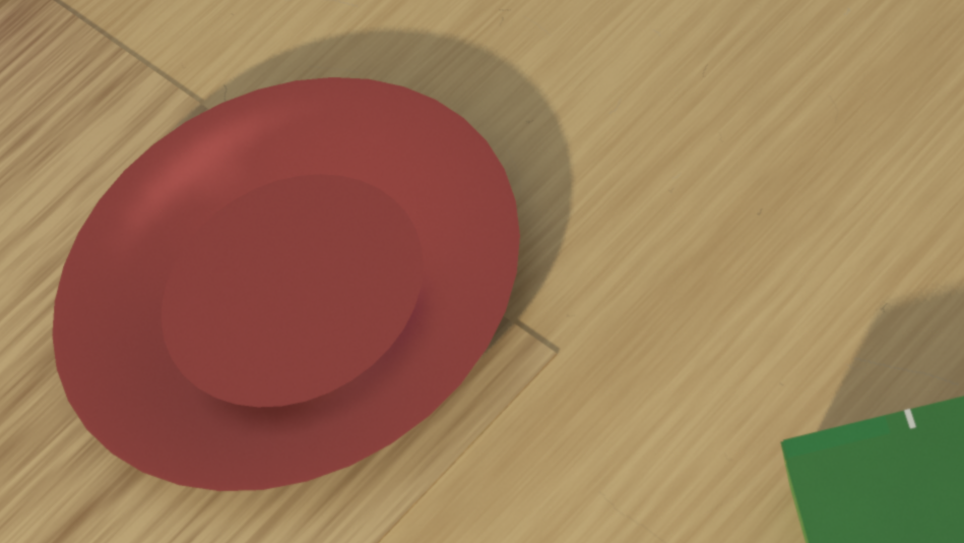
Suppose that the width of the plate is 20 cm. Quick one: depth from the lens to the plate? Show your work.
Real size ≈ 20.0 cm (as stated)
Edges: (68, 400), (503, 167)
Apparent size = √((503 − 68)² + (400 − 167)²) = 493 px
Focal length ≈ 1730 px
Distance = focal length × real size ÷ apparent size = 1730 × 20.0 ÷ 493 = 70.2 cm
